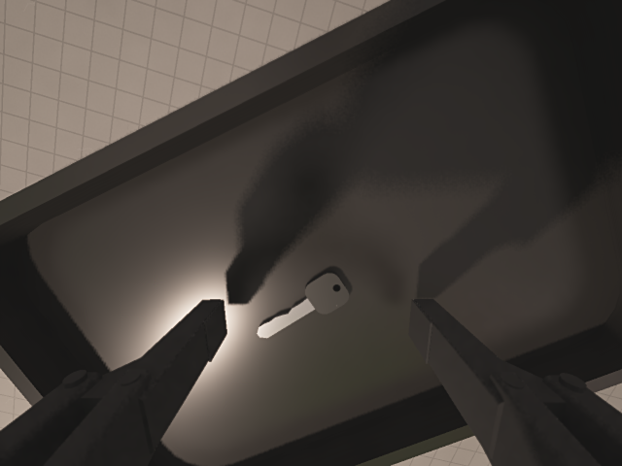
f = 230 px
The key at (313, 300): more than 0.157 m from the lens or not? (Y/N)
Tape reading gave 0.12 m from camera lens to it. N
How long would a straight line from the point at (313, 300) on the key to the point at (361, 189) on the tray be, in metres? 0.062 m
